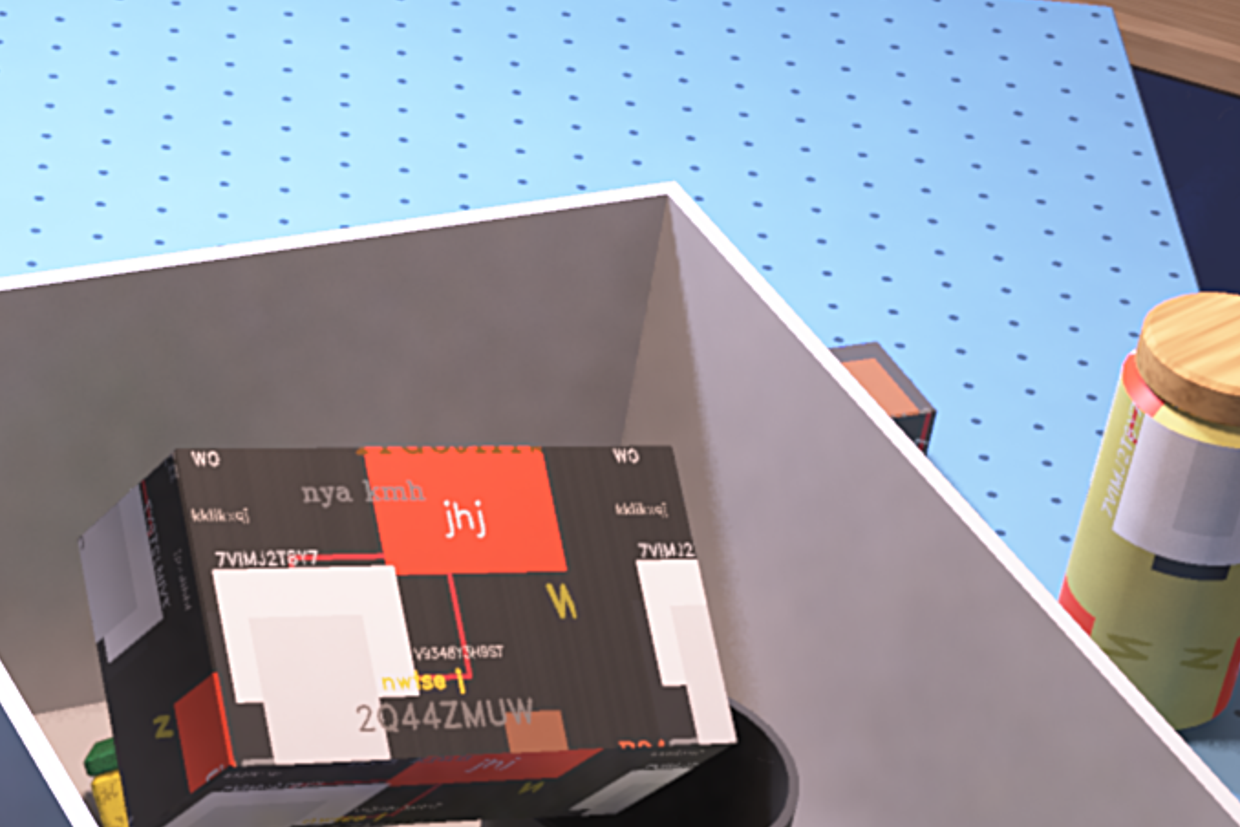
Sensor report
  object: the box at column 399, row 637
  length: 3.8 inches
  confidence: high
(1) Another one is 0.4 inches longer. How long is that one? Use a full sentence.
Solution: It works out to 4.2 inches.
